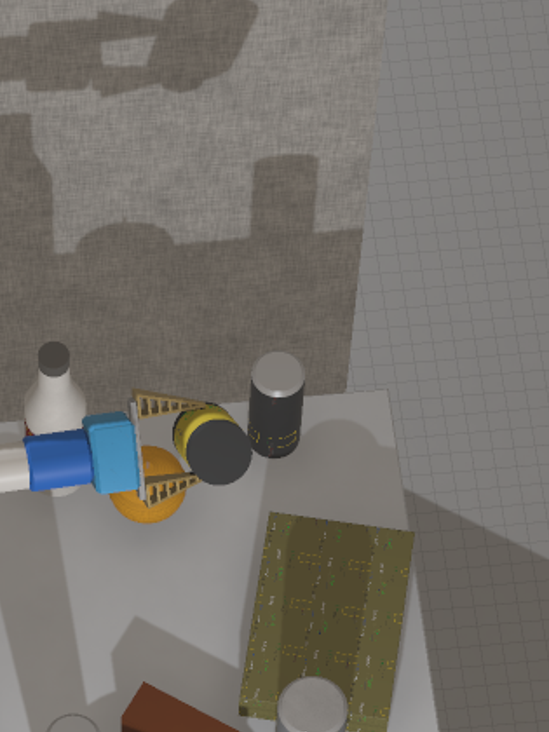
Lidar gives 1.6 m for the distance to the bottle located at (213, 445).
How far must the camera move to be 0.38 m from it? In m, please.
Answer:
1.22 m
